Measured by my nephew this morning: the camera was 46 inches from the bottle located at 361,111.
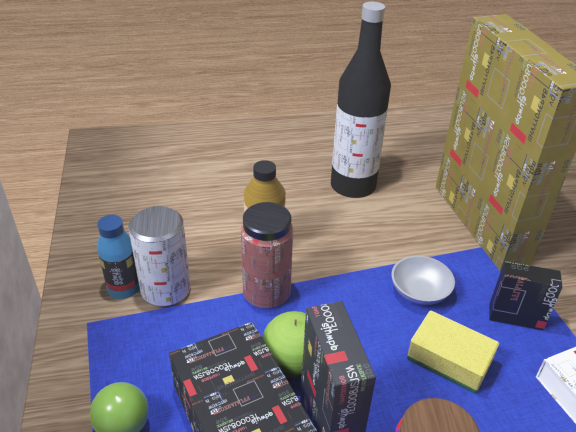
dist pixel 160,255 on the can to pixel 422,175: 25.4 inches.
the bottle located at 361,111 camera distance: 46 inches.
